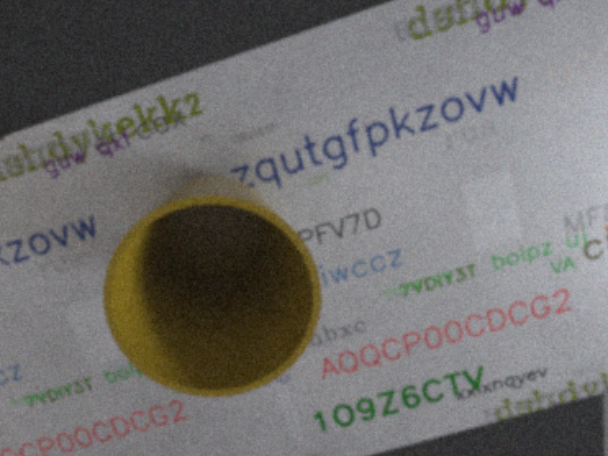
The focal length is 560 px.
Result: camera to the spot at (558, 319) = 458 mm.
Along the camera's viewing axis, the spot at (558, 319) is 458 mm out.
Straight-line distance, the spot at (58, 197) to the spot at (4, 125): 61 mm.
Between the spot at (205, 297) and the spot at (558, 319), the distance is 269 mm.
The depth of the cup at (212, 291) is 383 mm.
